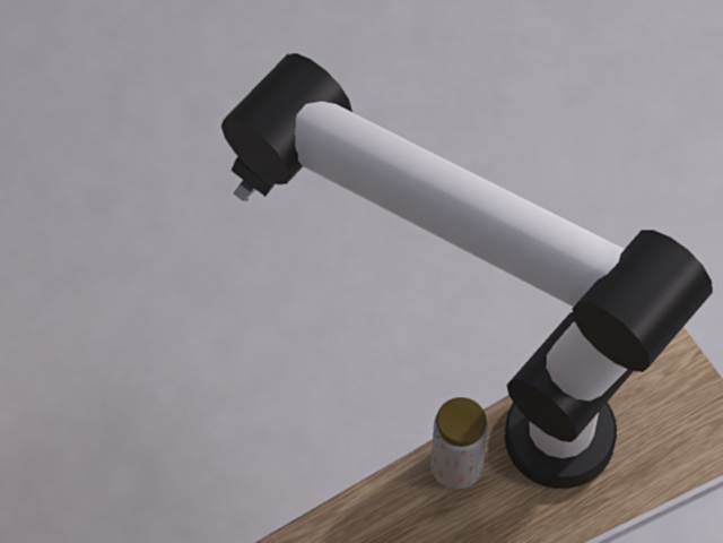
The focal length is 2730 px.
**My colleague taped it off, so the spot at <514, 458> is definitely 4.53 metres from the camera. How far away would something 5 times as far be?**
22.65 metres

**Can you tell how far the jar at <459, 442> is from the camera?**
4.36 metres

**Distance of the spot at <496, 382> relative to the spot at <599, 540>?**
1.27 metres

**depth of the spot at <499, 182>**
5.94 metres

